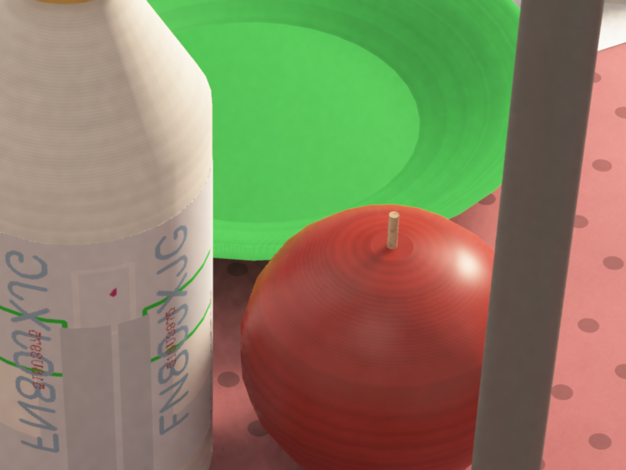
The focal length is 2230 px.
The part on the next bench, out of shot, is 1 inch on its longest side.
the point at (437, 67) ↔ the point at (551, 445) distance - 6.4 inches
